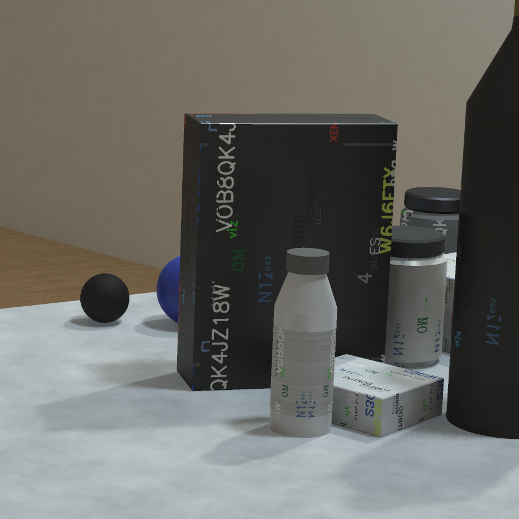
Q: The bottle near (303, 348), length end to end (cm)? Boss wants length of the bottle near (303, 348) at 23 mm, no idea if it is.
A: Probably 13.3 centimetres.
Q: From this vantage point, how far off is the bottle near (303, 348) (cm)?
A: I'd estimate 119.6 centimetres.
